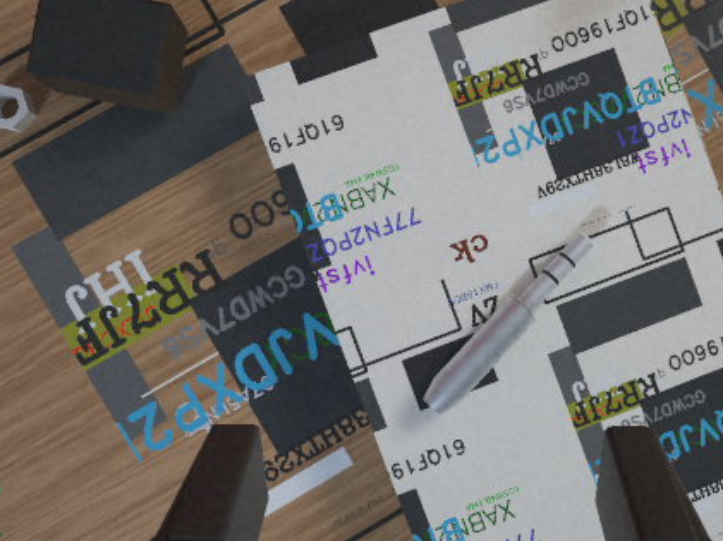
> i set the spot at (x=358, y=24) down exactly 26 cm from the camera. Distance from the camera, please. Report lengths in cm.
26 cm
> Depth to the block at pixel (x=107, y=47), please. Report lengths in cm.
23.3 cm
